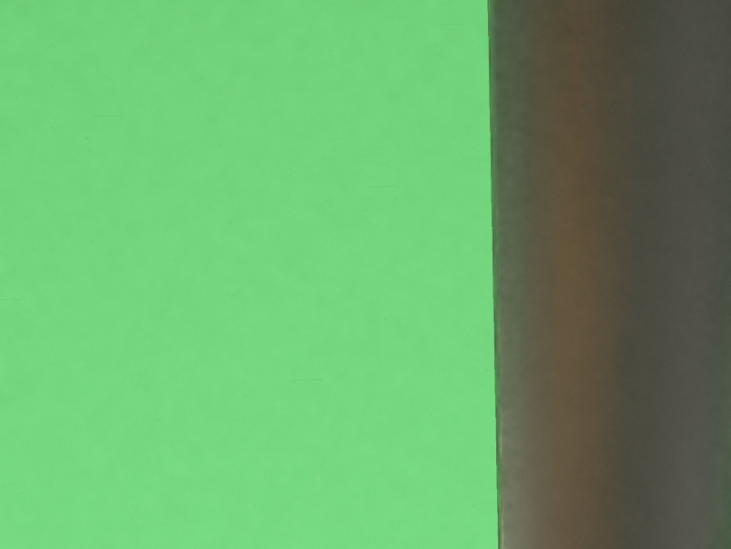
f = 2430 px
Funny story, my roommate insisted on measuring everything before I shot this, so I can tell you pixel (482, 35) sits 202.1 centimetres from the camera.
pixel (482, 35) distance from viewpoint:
202.1 centimetres.
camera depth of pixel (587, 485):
51.5 centimetres.
